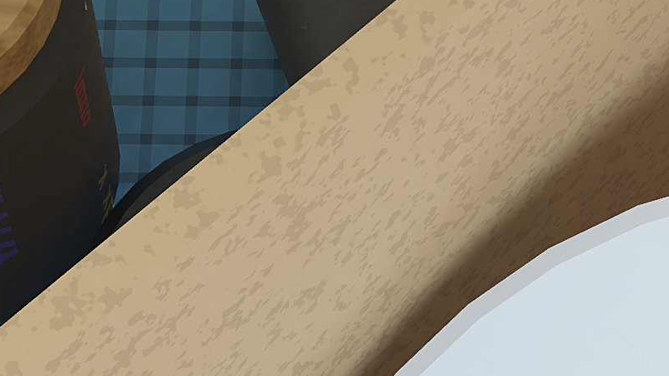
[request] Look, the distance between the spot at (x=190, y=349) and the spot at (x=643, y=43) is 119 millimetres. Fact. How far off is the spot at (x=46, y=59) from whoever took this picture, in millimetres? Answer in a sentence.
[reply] The camera sees the spot at (x=46, y=59) at a depth of 662 millimetres.
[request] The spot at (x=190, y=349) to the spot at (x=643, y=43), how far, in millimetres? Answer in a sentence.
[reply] The distance from the spot at (x=190, y=349) to the spot at (x=643, y=43) is 119 millimetres.
